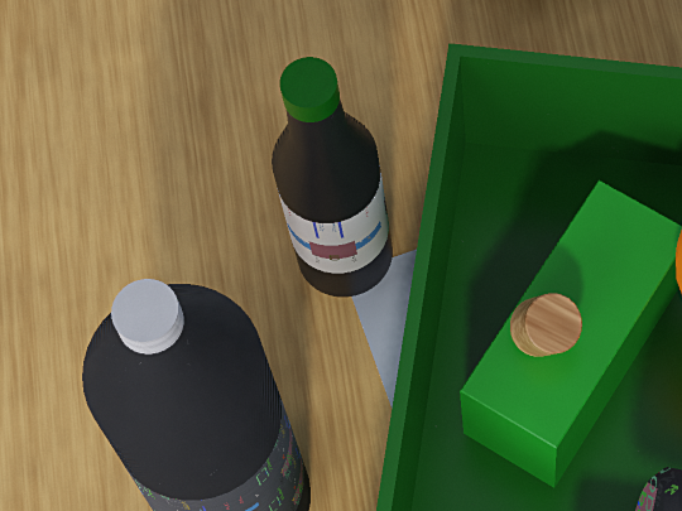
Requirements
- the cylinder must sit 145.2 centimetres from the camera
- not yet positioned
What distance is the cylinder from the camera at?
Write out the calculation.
True span ≈ 4.0 cm
Opposite edges: (510, 334), (580, 316)
Apparent span = √((580 − 510)² + (334 − 316)²) = 72 px
Focal length ≈ 1940 px
Depth = focal length × true span / apparent span = 1940 × 4.0 / 72 = 107.8 cm
